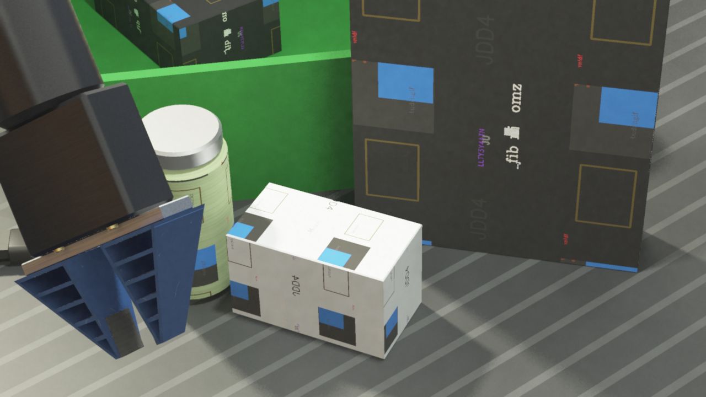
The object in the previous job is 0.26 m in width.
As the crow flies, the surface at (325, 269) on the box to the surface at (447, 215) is 0.136 m.
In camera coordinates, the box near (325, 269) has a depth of 1.042 m.
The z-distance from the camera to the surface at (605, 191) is 1.095 m.
